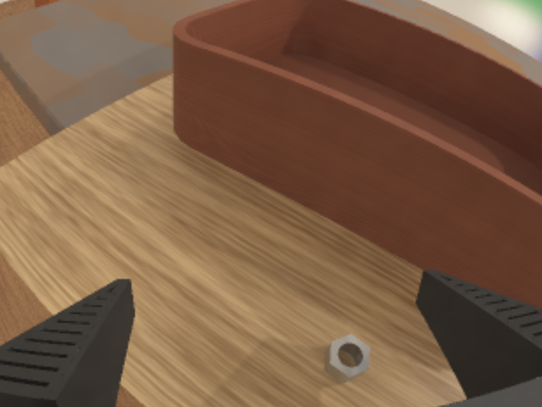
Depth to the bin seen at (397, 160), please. Approximately 15.7 centimetres.
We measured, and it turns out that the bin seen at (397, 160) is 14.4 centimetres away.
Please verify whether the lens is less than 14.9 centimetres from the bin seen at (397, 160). Yes.
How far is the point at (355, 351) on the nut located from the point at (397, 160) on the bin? Approximately 7.4 centimetres.
